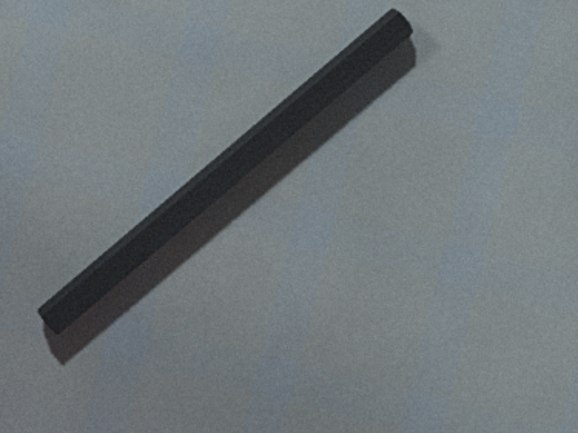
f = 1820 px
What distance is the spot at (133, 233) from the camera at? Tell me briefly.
257 millimeters.
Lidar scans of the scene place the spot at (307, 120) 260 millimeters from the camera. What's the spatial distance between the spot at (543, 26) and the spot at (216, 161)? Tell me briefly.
Straight line: 51 millimeters.
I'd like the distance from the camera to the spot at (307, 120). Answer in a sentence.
That's 260 millimeters.
